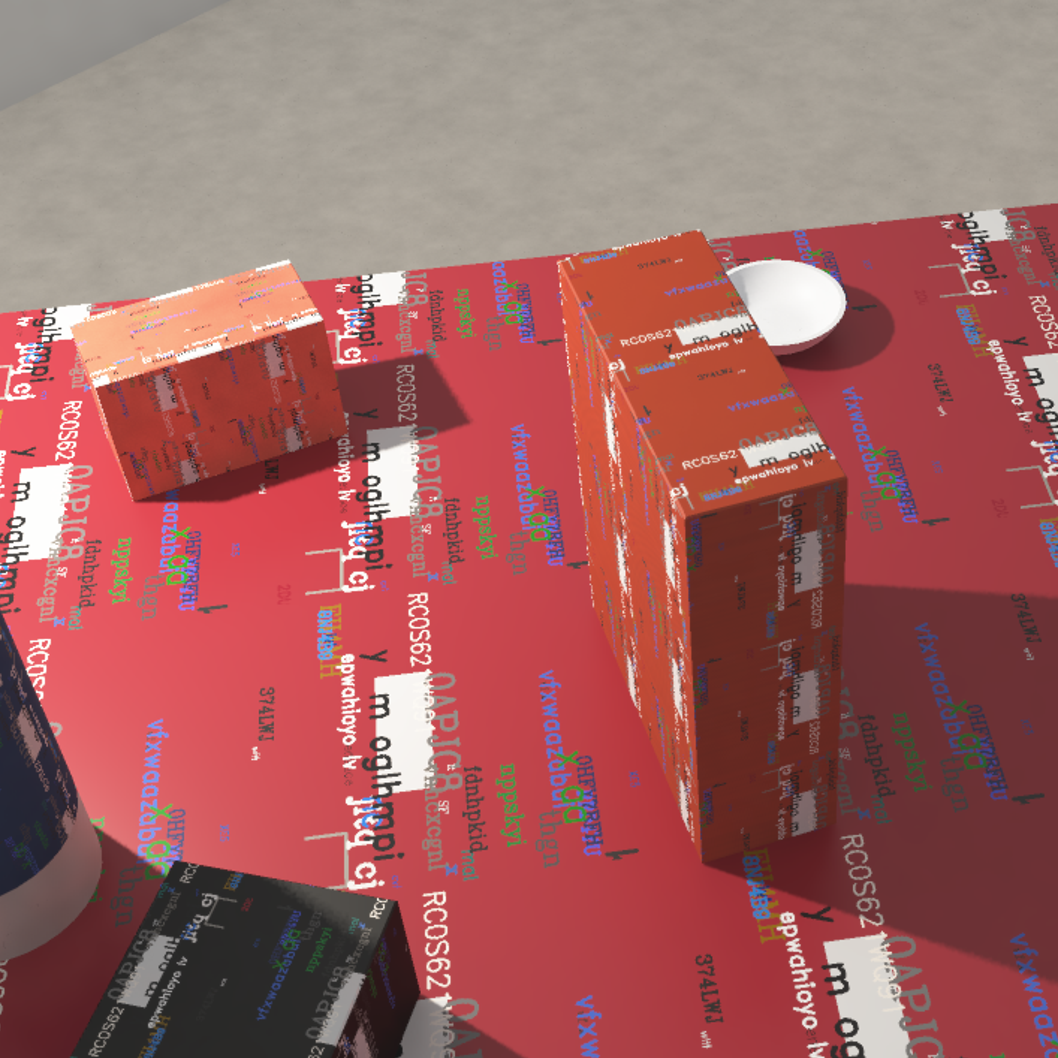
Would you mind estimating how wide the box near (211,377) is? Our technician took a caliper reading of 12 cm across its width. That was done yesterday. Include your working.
True size = 12.0 cm, as given
There's nothing to calculate: the width is 12.0 cm.
